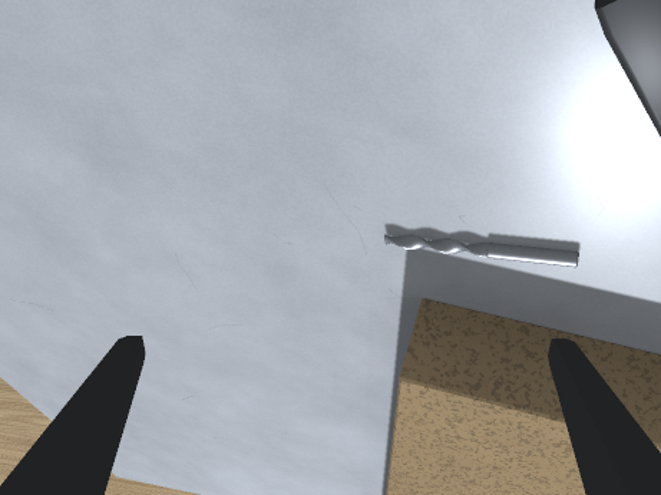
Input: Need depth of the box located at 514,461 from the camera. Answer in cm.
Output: About 23.2 centimetres.
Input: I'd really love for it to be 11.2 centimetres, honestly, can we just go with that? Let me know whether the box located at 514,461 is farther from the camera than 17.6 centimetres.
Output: yes
